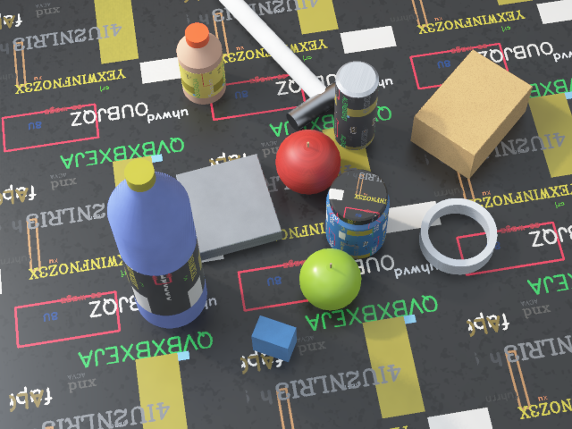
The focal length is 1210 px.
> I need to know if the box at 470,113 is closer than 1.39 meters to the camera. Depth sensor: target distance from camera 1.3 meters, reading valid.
Yes
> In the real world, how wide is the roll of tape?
About 0.08 meters
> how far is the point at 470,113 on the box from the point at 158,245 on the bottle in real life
About 0.41 meters
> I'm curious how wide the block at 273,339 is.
About 0.04 meters
